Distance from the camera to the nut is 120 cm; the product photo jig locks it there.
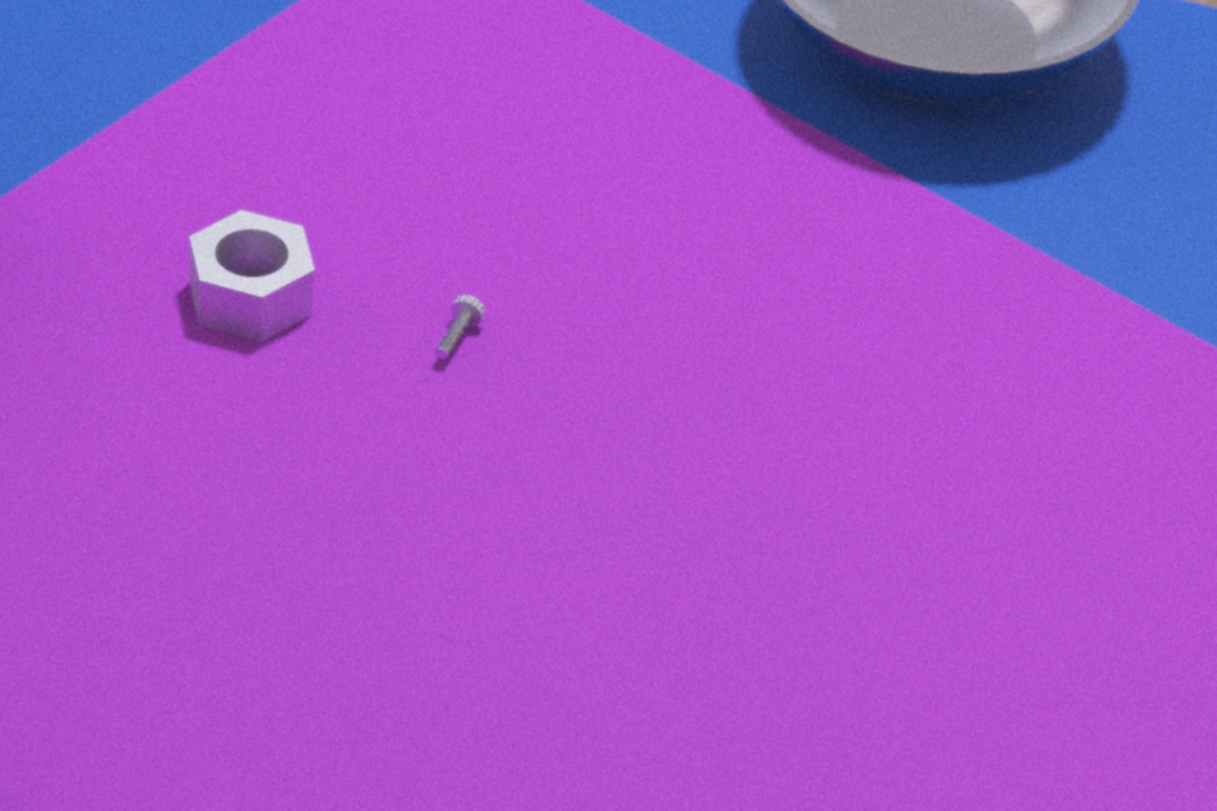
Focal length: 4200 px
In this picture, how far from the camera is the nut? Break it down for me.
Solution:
Depth = 120.0 cm, as given
Answer: 120.0 cm
